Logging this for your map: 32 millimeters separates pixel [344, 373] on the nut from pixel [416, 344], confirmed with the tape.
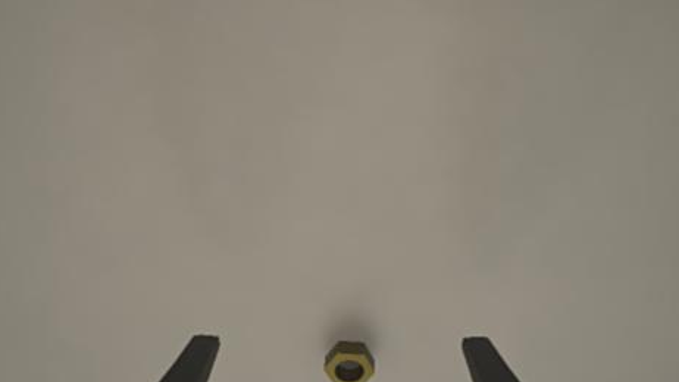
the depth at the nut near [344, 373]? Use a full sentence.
In camera coordinates, the nut near [344, 373] has a depth of 177 millimeters.

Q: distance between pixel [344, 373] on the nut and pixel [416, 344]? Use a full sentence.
A straight line from pixel [344, 373] on the nut to pixel [416, 344] would be 32 millimeters long.

